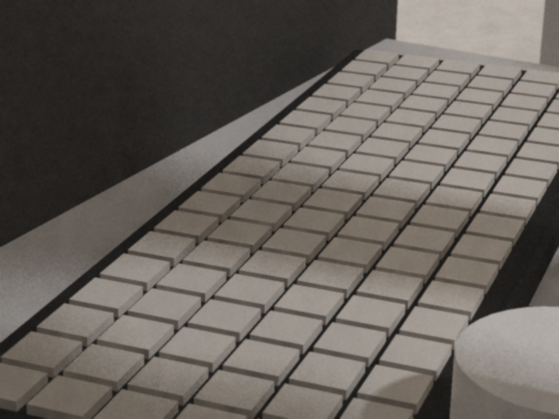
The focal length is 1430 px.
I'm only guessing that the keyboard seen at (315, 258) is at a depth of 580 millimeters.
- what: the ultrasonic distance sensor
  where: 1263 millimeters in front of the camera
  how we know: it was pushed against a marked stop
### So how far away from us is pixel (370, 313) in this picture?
414 millimeters

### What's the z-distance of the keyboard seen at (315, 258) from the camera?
456 millimeters

